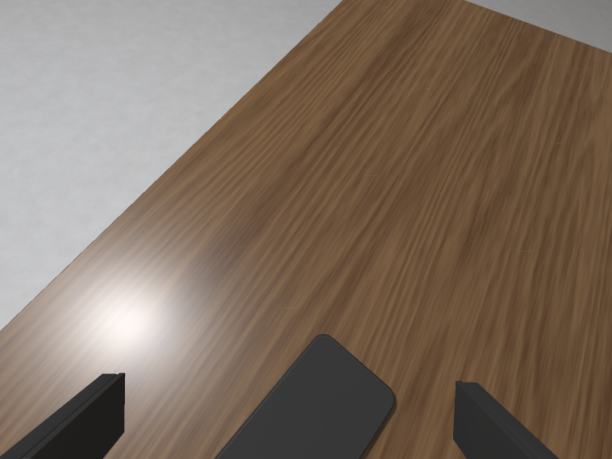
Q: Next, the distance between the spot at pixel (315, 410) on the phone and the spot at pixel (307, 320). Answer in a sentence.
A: A string stretched from the spot at pixel (315, 410) on the phone to the spot at pixel (307, 320) would measure 0.064 m.
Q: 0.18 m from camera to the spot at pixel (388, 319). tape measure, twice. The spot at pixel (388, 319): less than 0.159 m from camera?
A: no
